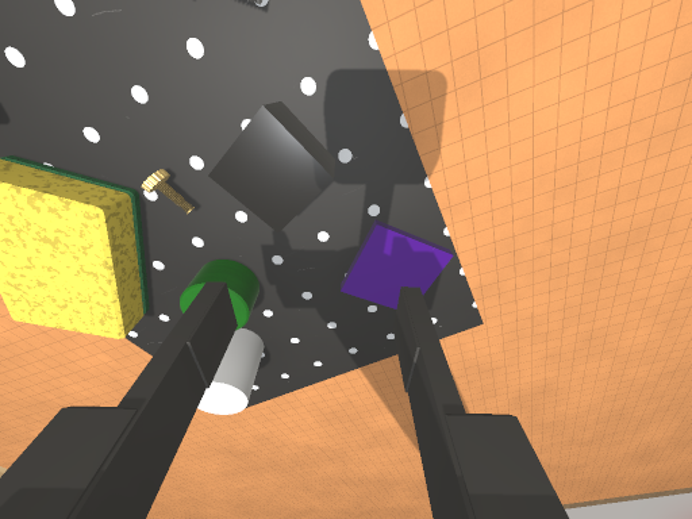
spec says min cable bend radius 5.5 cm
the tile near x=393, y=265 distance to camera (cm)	17
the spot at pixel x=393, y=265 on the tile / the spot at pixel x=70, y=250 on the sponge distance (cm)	18
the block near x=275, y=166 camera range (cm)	11
